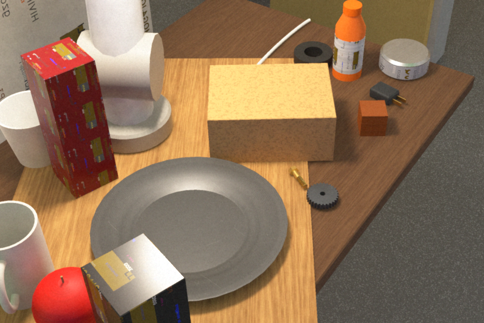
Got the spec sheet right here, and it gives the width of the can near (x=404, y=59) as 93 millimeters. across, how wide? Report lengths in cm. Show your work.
Actual size = 9.3 cm (your figure)
There's nothing to calculate: the width is 9.3 cm.
